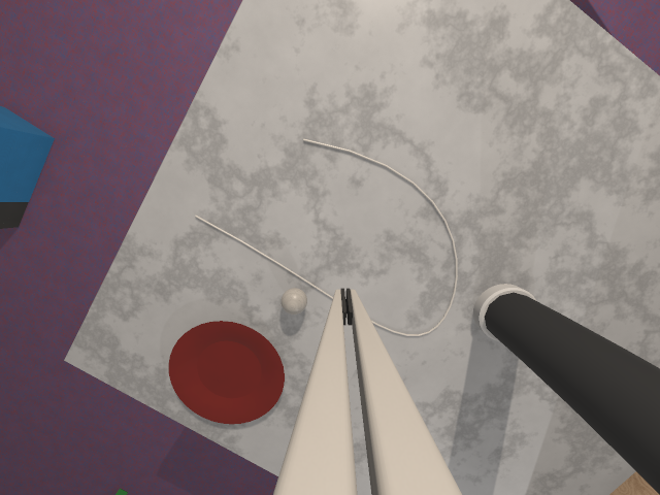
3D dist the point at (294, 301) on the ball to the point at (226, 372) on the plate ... 195mm.
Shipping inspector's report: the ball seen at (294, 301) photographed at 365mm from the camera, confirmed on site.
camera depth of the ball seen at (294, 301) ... 365mm.
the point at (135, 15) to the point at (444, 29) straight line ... 1340mm.
